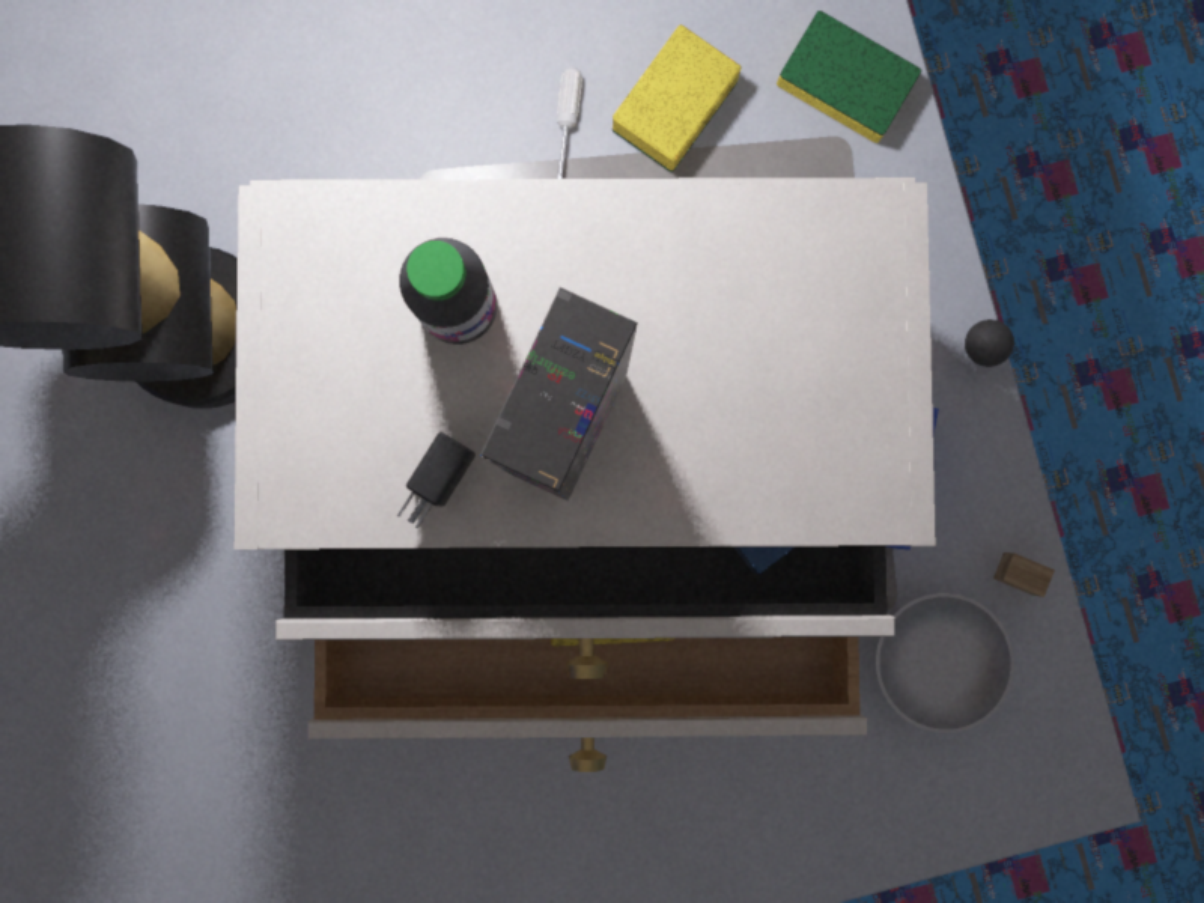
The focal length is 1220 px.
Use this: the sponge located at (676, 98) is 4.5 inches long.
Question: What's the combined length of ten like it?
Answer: Going by the figure you gave, it's 45 inches.

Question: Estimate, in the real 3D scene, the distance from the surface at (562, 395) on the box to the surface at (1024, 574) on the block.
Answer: 25.3 inches

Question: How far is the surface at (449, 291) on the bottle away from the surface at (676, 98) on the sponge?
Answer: Straight line: 19 inches.

